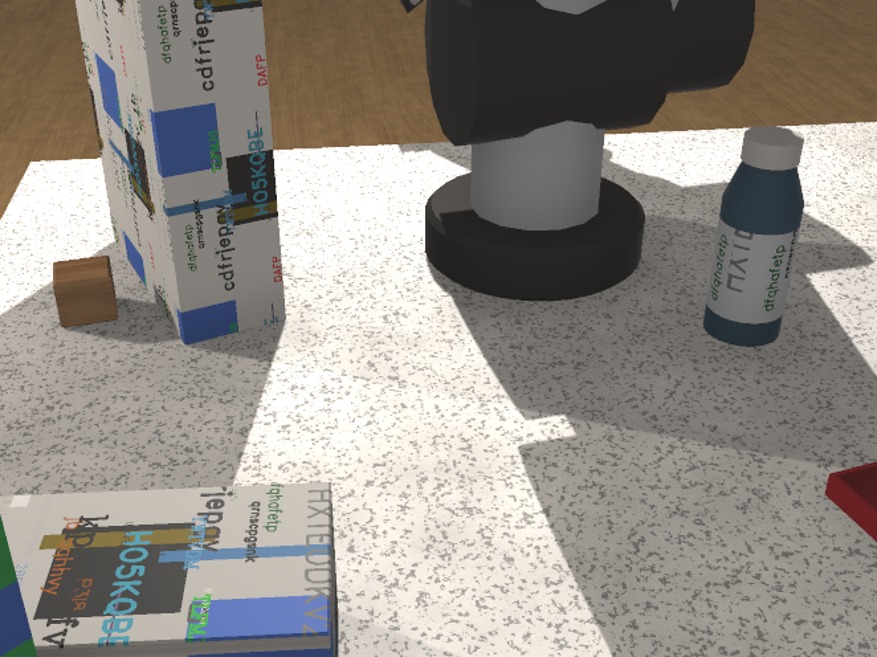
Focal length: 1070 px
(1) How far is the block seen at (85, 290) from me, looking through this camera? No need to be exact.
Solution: Roughly 61 cm from the viewpoint.
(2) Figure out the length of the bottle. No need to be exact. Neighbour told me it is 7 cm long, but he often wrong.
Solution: 12 cm.
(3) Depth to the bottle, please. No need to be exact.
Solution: The depth is 57 cm.
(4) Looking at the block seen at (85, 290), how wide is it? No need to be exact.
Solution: Somewhere near 3 cm.
